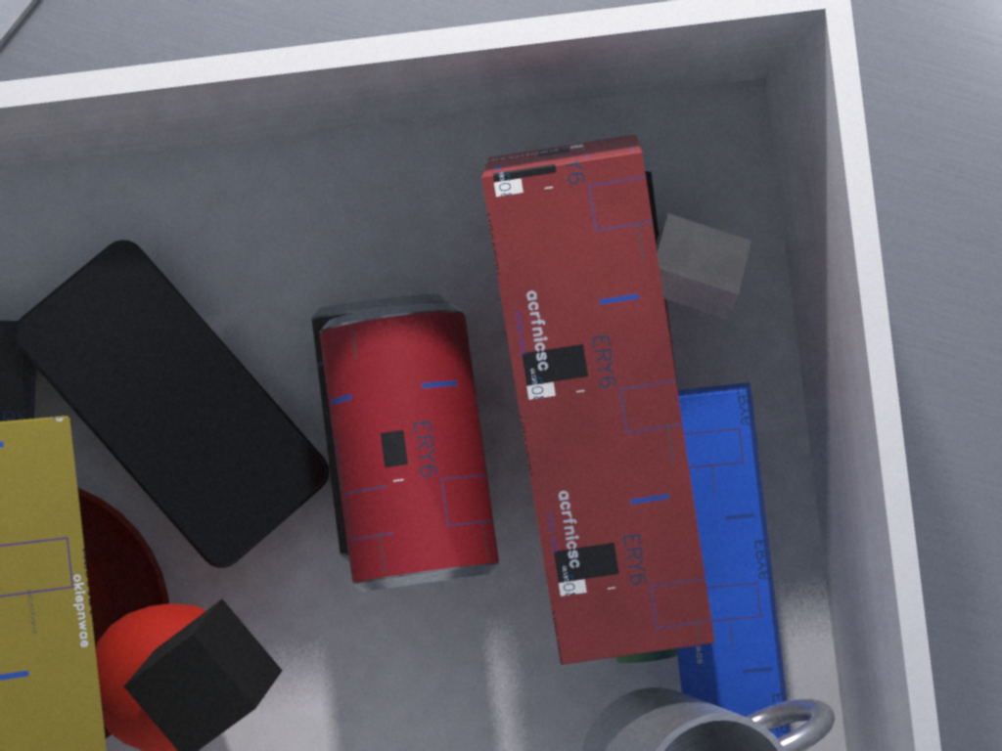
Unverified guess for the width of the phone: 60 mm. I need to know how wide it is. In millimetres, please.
75 mm.

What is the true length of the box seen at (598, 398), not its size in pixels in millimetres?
218 mm.

